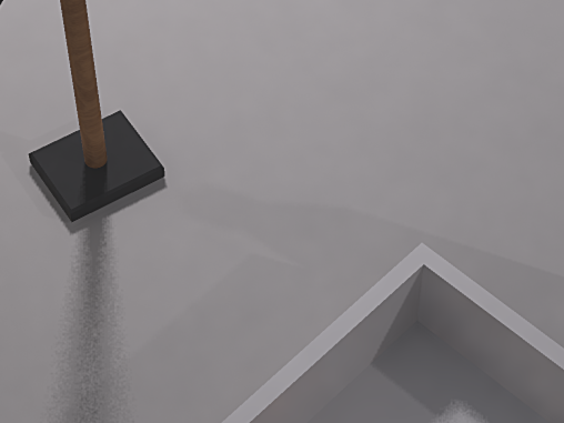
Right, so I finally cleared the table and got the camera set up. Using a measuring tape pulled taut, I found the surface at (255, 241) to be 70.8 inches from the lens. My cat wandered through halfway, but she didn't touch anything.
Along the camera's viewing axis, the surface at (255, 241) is 70.8 inches out.
